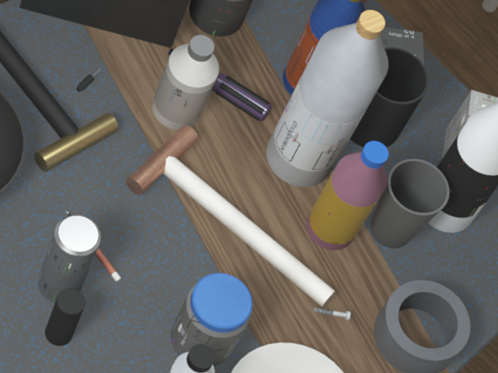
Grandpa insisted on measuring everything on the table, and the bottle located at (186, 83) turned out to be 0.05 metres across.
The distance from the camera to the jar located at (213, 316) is 1.87 metres.
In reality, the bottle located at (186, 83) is 0.05 metres wide.
